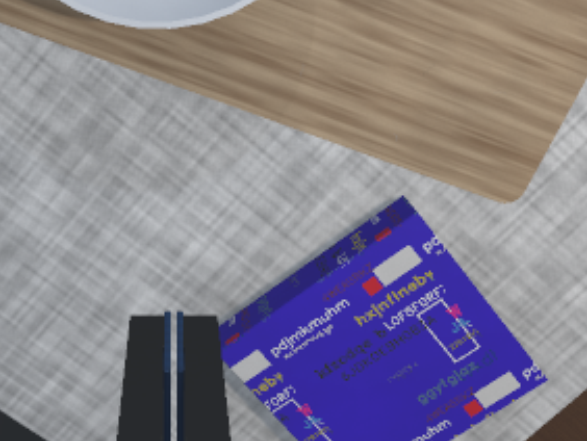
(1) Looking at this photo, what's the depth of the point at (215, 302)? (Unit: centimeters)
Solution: 39.1
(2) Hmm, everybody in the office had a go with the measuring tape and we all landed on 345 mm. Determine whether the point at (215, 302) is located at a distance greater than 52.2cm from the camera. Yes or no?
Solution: no
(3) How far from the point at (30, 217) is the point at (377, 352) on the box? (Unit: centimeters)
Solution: 17.7
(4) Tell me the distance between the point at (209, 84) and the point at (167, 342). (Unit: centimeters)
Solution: 22.2
